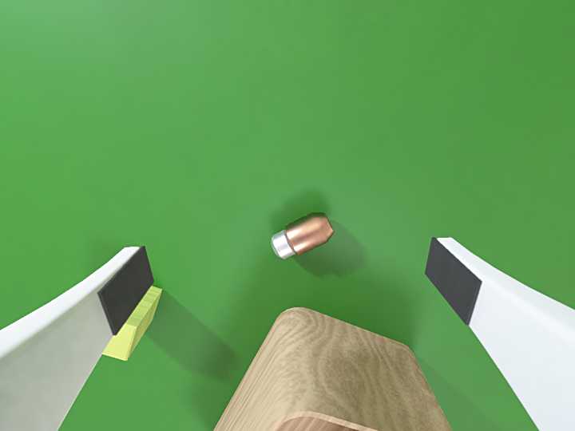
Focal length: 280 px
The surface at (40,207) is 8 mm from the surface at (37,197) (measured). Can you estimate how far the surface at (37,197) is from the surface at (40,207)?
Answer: 8 mm.
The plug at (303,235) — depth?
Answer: 186 mm.
